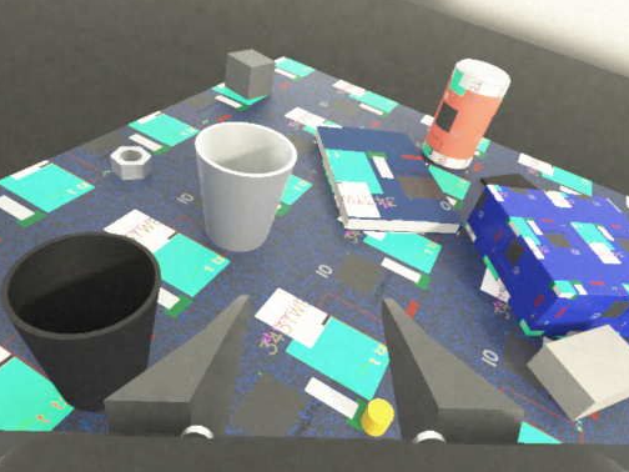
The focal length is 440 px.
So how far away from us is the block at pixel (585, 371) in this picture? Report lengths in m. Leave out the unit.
0.329
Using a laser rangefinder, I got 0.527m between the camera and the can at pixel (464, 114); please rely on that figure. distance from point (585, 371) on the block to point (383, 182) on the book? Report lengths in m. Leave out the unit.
0.258
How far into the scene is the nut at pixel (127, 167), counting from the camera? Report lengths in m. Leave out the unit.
0.421
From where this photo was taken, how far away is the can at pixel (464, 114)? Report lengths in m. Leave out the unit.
0.527
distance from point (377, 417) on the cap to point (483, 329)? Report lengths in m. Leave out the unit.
0.148
